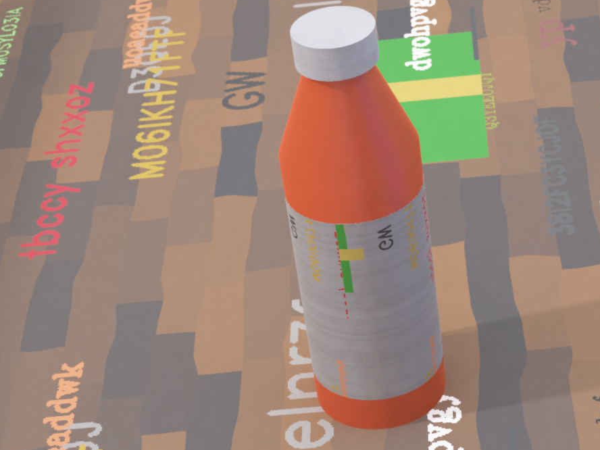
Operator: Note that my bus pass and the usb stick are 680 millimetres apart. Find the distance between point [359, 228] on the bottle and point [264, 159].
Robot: 229 millimetres
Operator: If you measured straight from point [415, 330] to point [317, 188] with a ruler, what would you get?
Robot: 76 millimetres
